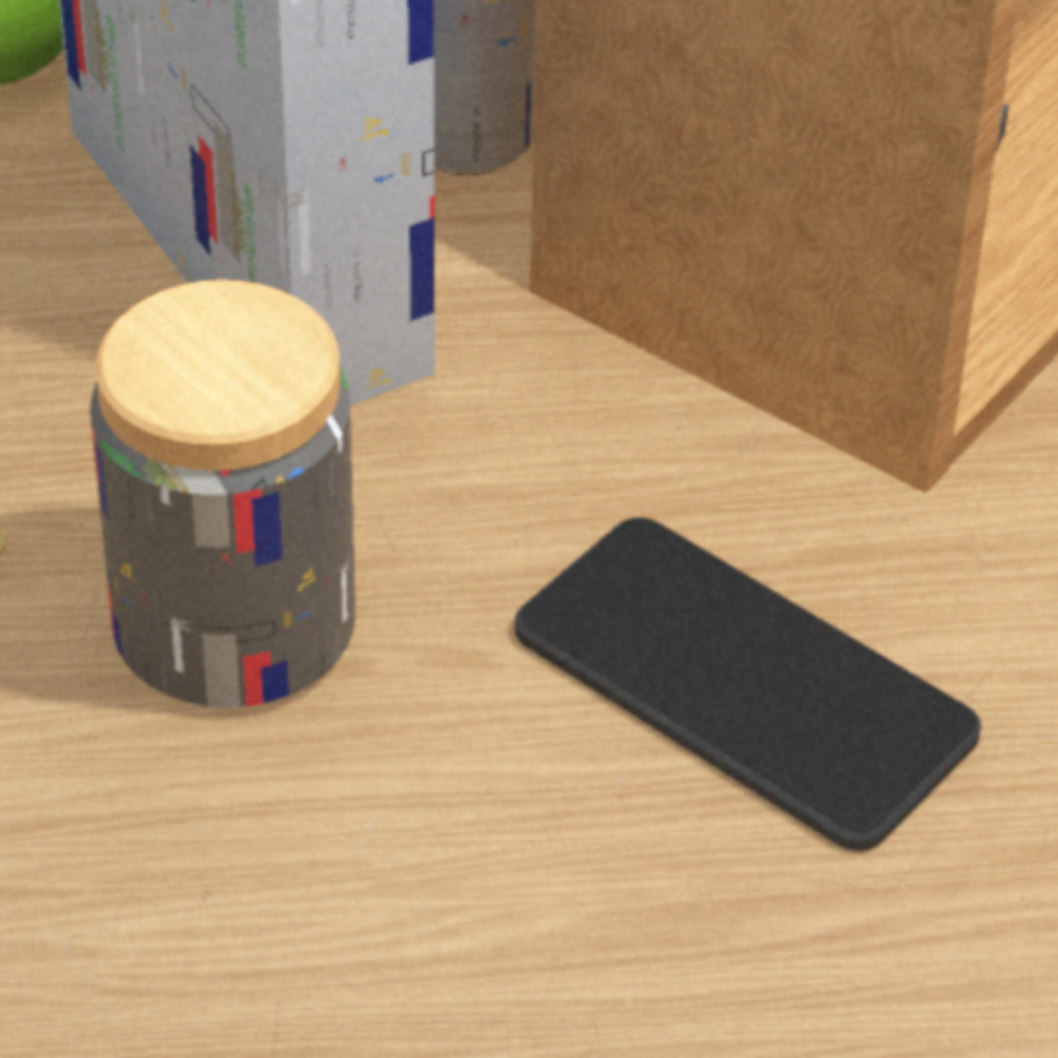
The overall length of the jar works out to 0.14 m.
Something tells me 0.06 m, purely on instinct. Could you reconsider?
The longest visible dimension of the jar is 0.14 m.
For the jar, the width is 0.08 m.
